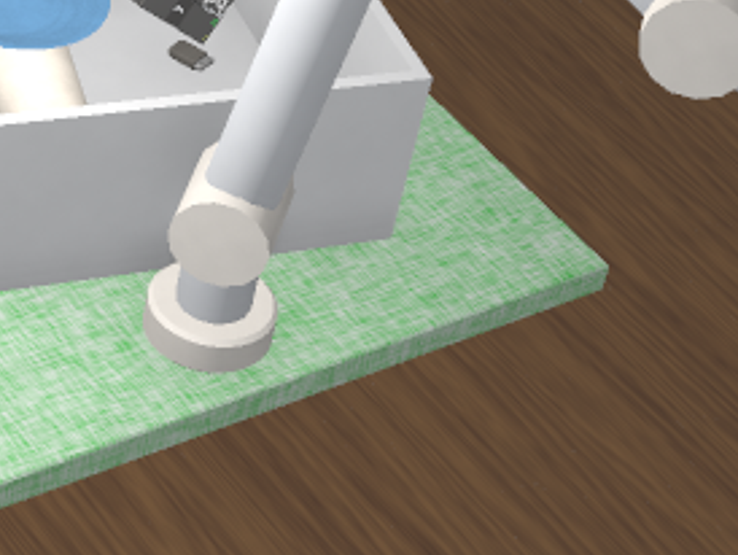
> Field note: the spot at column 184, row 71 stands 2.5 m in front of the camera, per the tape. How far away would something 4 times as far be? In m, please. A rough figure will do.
10 m
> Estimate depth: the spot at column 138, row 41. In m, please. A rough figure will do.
2.5 m
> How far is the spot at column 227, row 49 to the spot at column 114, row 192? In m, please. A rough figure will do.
0.4 m
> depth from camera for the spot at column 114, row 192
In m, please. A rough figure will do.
2.2 m
